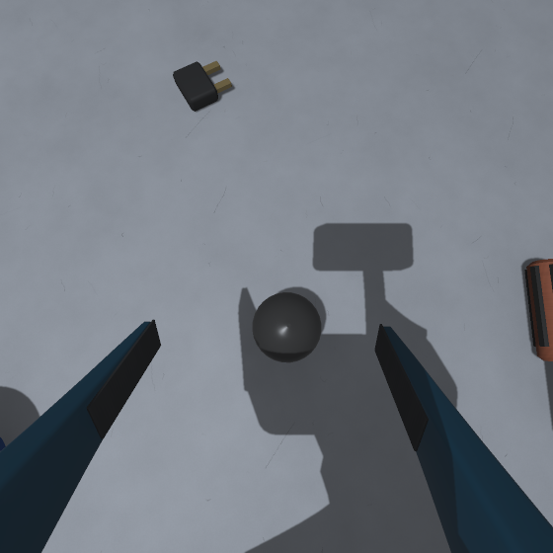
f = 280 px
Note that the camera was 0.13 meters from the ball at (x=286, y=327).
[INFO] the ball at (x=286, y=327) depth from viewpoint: 0.13 meters
